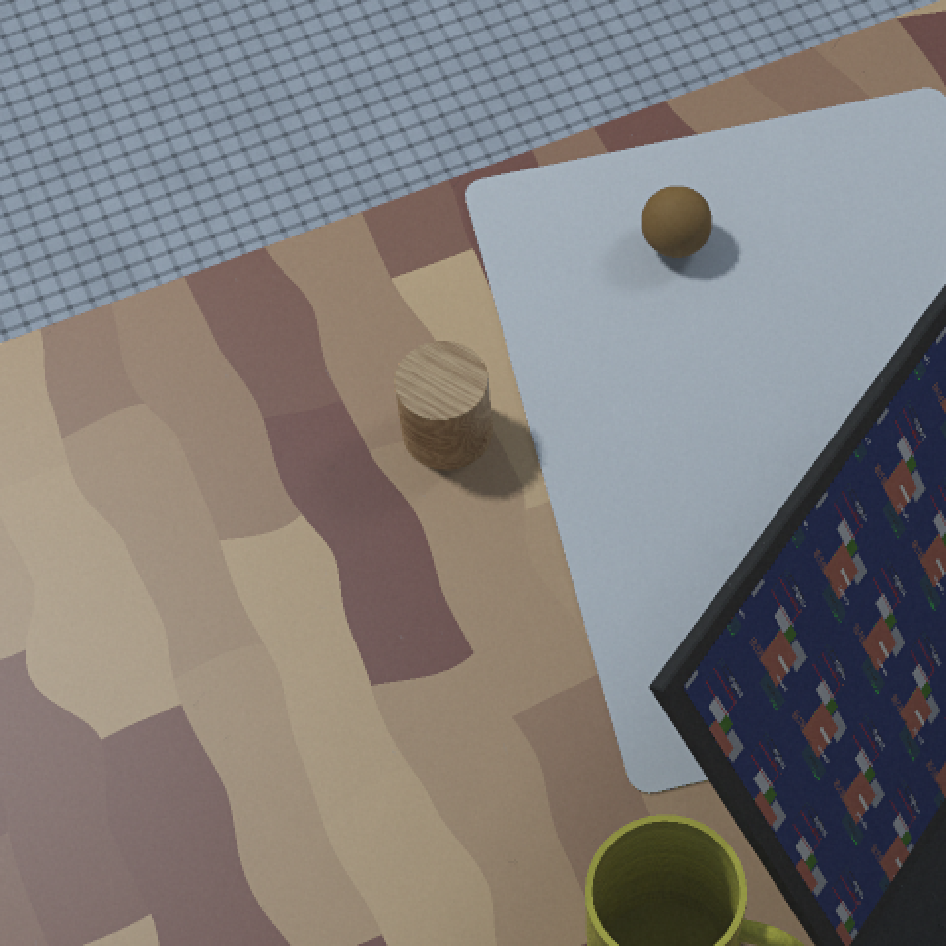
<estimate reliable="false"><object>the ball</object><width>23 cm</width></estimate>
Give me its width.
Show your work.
Depth: about 129.4 cm
Opposite edges: (652, 246), (701, 197)
Span in pixels = sqrt((701 - 652)^2 + (246 - 197)^2) = 69 px
Focal length: about 2360 px
Actual span = depth * span in pixels / focal length = 129.4 * 69 / 2360 = 3.8 cm
